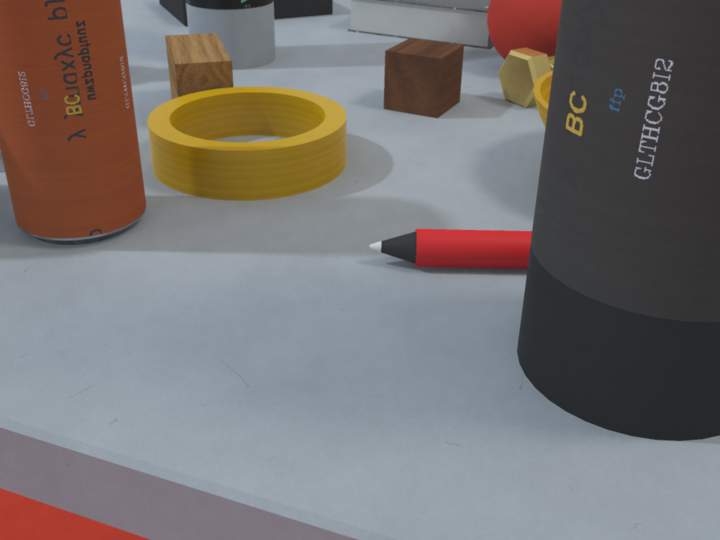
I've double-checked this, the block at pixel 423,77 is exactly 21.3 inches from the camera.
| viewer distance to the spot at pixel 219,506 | 9.8 inches |
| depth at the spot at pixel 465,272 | 14.4 inches |
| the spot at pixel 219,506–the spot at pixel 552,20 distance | 18.5 inches |
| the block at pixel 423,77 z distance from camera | 21.3 inches |
